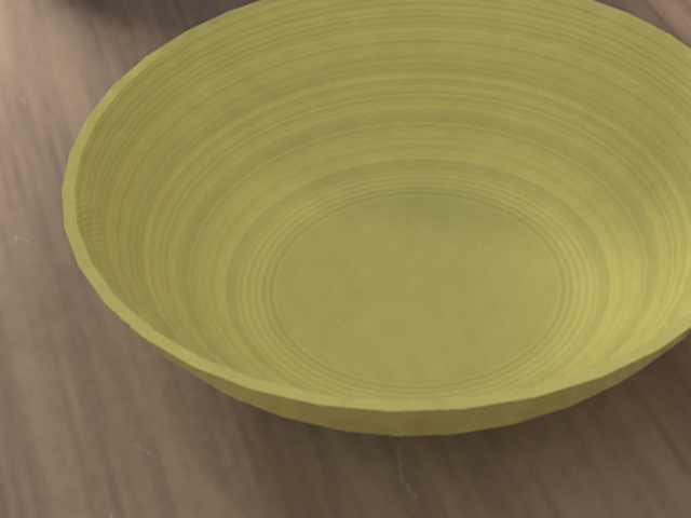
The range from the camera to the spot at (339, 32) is 45.5 cm.
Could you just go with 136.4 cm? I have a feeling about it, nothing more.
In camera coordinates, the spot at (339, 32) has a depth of 45.5 cm.
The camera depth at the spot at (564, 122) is 44.3 cm.
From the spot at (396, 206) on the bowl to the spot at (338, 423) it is 11.5 cm.
